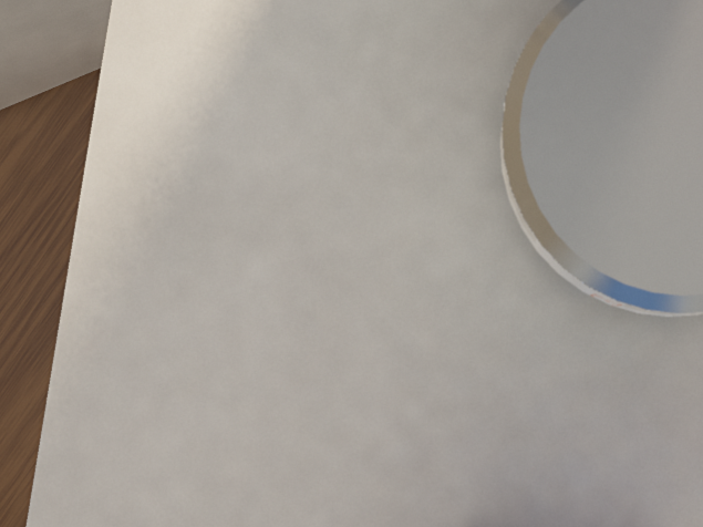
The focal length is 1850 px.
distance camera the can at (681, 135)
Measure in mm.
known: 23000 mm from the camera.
I think there's been a mix-up: it looks like 426 mm, not 23000 mm.
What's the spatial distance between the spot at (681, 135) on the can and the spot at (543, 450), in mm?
Around 88 mm, point to point.
